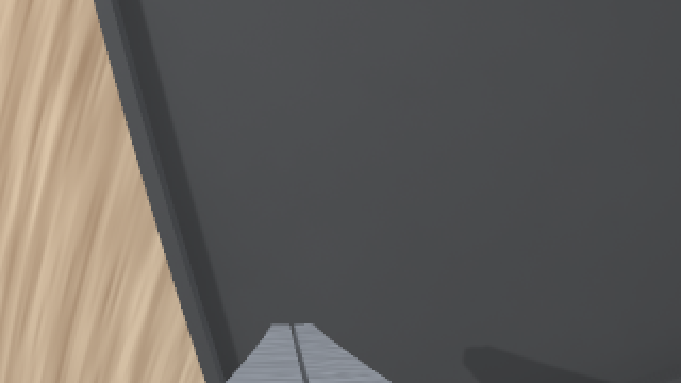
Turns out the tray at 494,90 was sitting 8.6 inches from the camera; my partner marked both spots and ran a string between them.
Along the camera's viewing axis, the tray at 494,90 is 8.6 inches out.
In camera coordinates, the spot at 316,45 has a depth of 8.1 inches.
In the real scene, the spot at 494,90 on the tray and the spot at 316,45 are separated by 2.6 inches, point to point.
